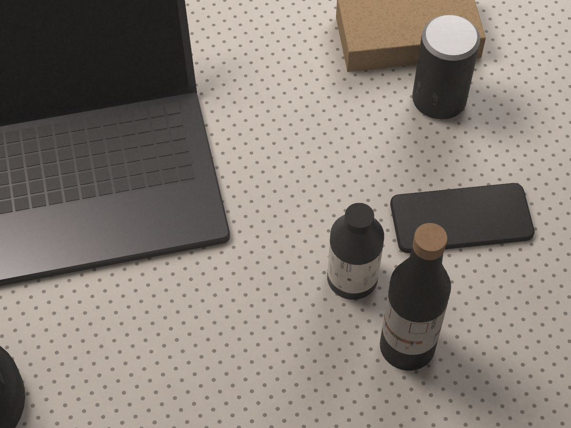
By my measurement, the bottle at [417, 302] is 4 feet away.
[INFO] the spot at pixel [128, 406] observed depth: 4 feet
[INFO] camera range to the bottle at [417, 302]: 4 feet
